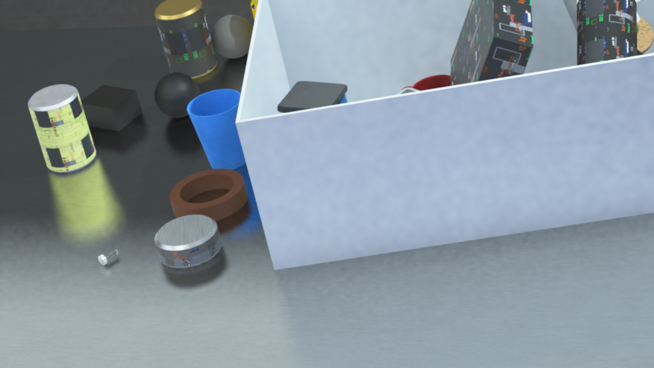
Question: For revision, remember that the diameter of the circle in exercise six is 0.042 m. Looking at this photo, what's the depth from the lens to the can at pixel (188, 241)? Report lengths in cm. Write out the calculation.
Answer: Real span ≈ 8.4 cm
Opposite edges: (157, 250), (218, 232)
Span in pixels = √((218 − 157)² + (250 − 232)²) = 64 px
Focal length ≈ 2290 px
Distance = focal length × real span ÷ span in pixels = 2290 × 8.4 ÷ 64 = 300.6 cm
